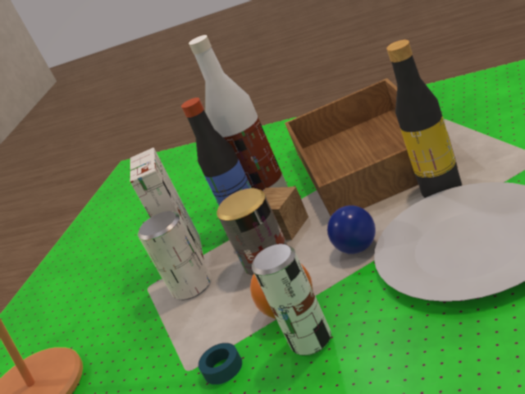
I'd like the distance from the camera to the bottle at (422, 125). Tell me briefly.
About 929mm from the camera.

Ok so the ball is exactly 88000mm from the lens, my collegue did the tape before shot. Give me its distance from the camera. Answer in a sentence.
88000mm can't be right. It looks like about 914mm.

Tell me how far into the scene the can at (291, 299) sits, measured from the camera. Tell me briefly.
774mm from the camera.

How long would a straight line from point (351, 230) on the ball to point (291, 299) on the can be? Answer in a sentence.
It's about 179mm.

